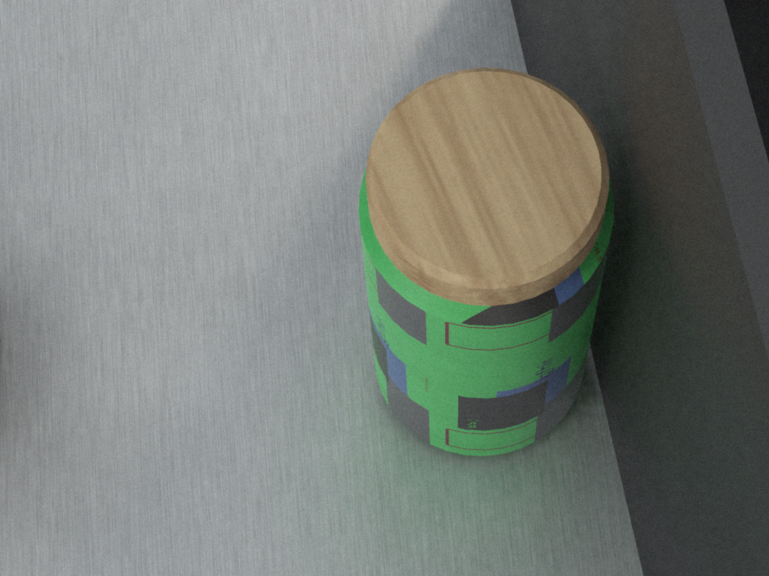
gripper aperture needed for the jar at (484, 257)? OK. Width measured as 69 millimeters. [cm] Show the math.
Real size: about 6.9 cm (given)
Answer: 6.9 cm
